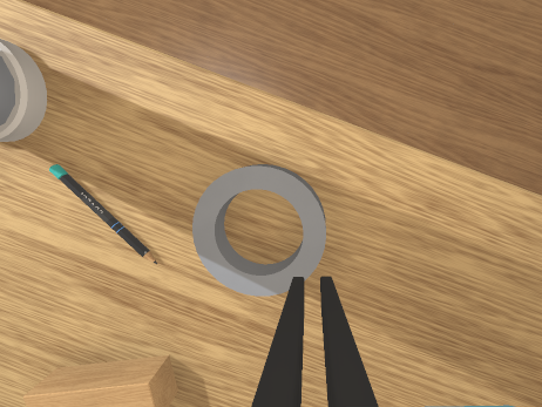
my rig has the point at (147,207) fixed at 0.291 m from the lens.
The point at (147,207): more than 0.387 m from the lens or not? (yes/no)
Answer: no
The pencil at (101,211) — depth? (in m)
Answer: approximately 0.292 m
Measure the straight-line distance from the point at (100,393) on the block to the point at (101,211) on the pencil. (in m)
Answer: approximately 0.169 m
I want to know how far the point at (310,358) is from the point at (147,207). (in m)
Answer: approximately 0.221 m
